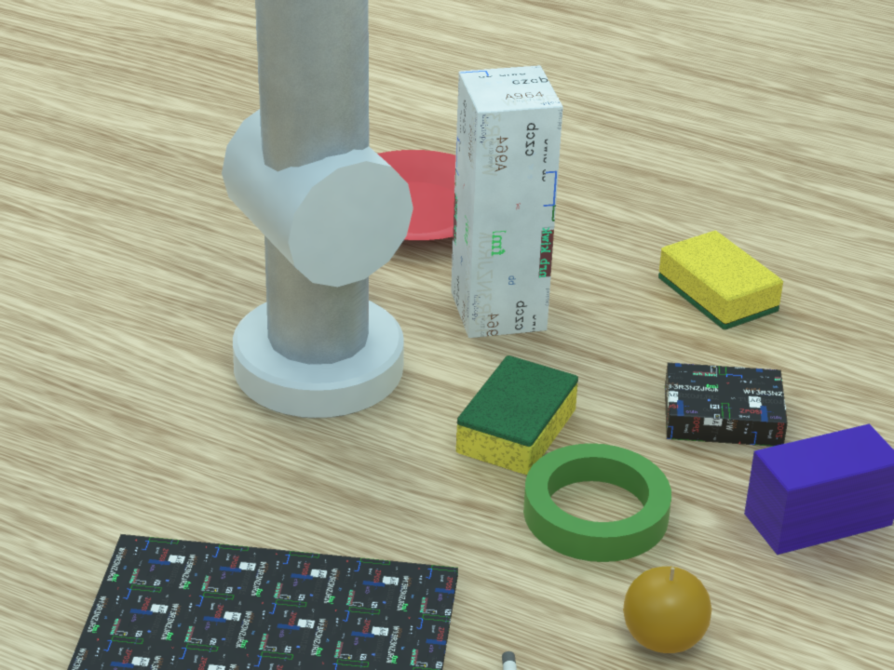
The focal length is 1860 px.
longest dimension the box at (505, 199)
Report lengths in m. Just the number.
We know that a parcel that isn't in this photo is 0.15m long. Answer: 0.23
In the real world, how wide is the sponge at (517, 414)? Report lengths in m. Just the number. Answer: 0.07
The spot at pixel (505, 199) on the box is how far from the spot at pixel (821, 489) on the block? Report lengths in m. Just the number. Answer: 0.36
